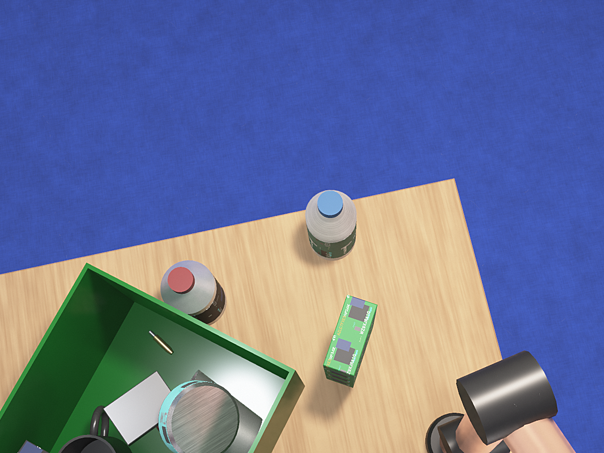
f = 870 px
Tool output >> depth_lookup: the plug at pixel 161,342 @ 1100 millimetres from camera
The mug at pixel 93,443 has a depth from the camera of 1077 millimetres.
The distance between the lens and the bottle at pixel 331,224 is 999 millimetres.
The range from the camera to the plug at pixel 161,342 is 1100 millimetres.
